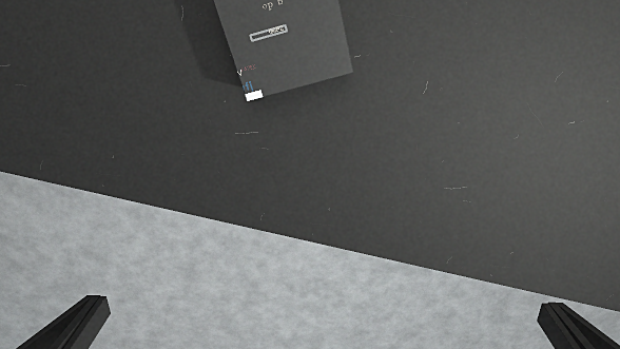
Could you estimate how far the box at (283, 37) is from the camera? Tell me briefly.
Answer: Roughly 306 mm.
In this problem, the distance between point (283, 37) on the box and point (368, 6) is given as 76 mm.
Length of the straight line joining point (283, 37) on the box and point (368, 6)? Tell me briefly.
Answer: Straight line: 76 mm.
